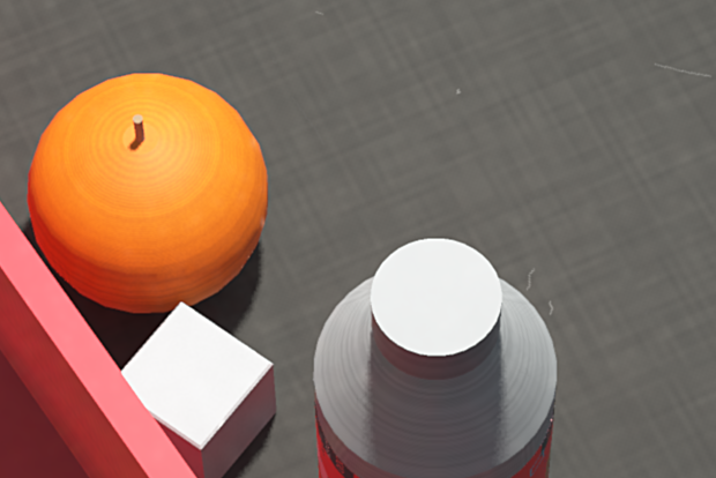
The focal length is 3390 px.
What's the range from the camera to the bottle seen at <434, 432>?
78.9 cm
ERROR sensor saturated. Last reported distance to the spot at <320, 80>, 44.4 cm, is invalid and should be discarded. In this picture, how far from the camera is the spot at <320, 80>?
94.8 cm
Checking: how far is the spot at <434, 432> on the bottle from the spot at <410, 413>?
0.7 cm
